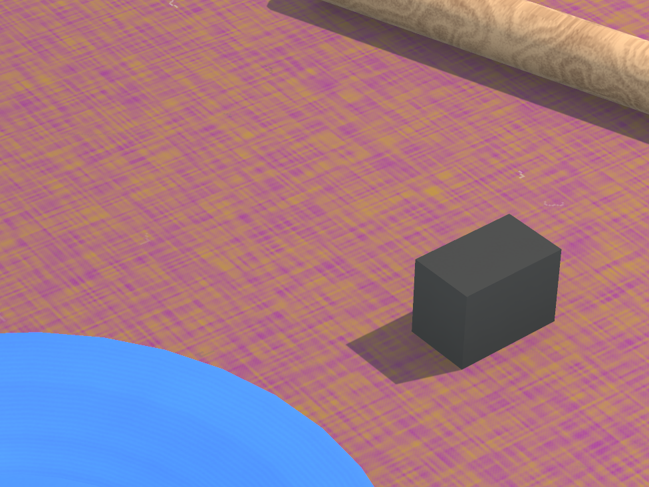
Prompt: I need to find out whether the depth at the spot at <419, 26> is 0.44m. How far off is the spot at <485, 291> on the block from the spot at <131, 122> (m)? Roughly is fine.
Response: 0.18m

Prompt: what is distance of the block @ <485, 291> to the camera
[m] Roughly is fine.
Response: 0.69m

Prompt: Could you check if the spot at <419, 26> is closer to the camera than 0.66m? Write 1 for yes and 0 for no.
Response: 0

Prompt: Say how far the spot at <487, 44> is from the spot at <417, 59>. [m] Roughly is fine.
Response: 0.03m

